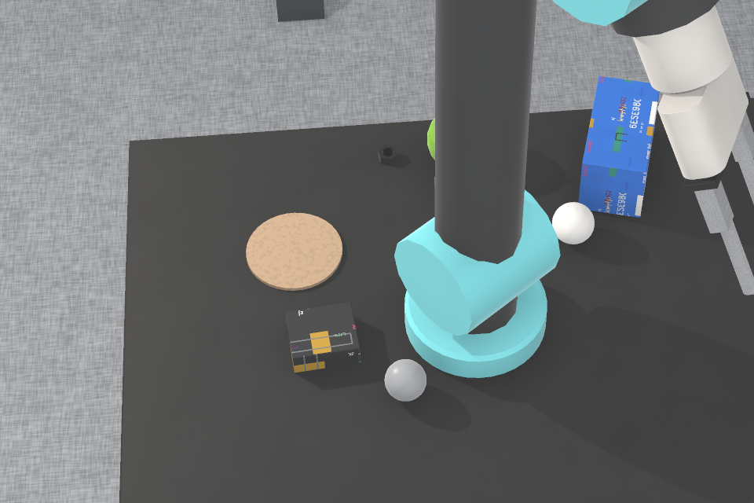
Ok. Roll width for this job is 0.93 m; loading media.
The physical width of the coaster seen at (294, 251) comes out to 0.1 m.
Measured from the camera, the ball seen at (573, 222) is 1.73 m away.
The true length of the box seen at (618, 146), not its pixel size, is 0.14 m.
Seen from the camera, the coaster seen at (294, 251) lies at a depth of 1.76 m.
